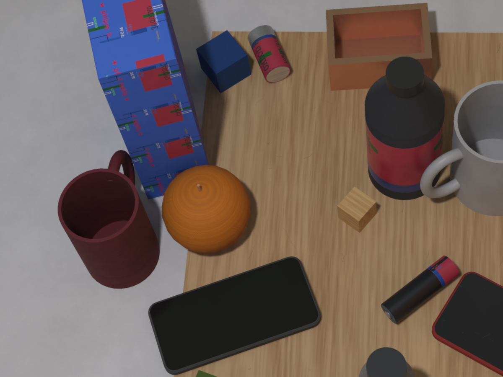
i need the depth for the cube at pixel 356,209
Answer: 1064 mm.
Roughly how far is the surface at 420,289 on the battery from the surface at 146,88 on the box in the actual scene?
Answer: 287 mm.
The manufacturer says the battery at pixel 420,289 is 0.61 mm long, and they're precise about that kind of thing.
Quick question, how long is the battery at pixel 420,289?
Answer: I think there's been a mix-up: it looks like 73 mm, not 0.61 mm.
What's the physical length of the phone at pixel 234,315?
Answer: 140 mm.
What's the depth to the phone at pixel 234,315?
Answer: 1049 mm.
